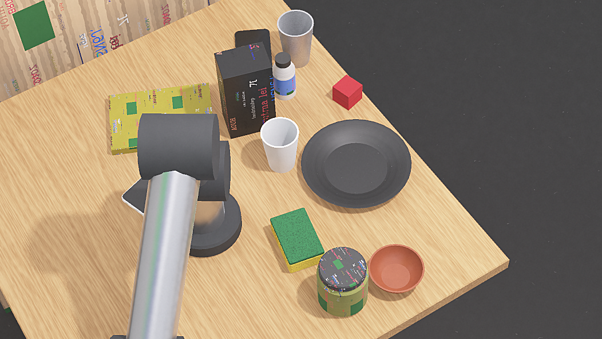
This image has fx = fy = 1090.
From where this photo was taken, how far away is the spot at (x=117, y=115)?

2.07 m

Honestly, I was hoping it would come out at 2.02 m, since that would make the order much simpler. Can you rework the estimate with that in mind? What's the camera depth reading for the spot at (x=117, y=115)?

2.07 m

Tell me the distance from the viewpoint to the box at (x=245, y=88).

1.94 m

